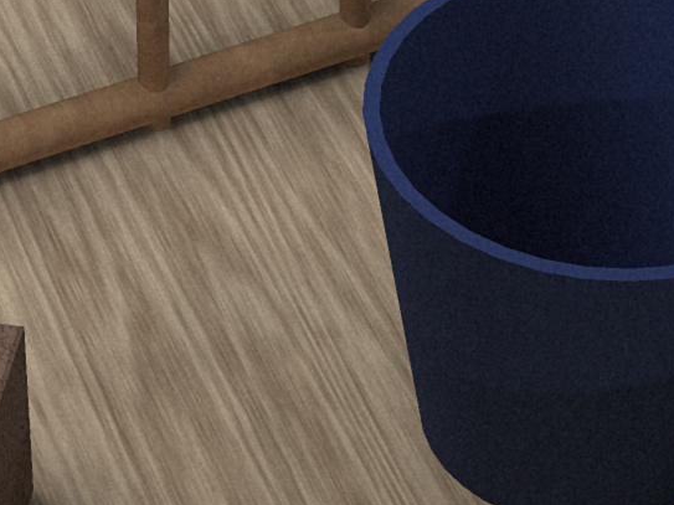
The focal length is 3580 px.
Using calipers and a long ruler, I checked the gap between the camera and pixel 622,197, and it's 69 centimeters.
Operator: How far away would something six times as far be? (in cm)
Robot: 414 centimeters
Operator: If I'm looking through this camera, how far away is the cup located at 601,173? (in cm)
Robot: 68.8 centimeters
